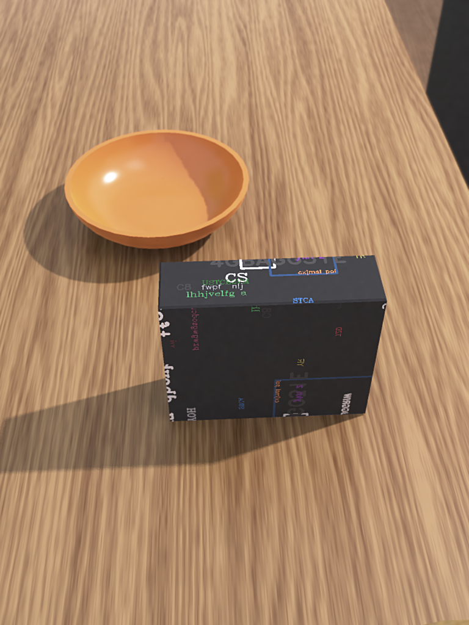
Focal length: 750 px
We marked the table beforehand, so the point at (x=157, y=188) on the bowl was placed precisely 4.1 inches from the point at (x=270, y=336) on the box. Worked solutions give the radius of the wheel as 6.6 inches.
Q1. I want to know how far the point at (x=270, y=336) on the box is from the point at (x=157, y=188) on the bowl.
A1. I get 4.1 inches.

